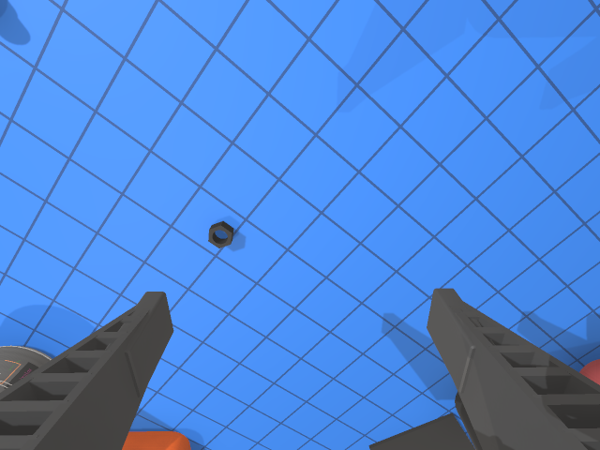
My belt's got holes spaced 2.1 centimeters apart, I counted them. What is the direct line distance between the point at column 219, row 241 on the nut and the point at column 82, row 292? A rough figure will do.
12 centimeters.
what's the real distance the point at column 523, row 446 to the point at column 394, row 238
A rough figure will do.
18 centimeters.
